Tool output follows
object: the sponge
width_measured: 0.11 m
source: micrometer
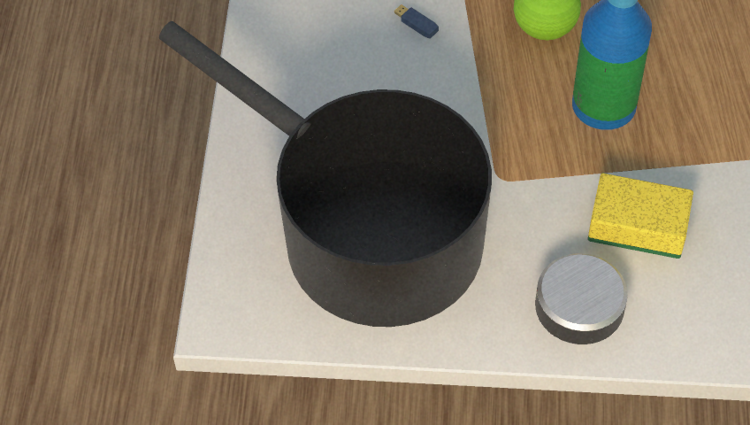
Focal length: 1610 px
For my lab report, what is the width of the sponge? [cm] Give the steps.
Real span ≈ 11.0 cm, as given
No estimate is needed, so the answer is 11.0 cm.
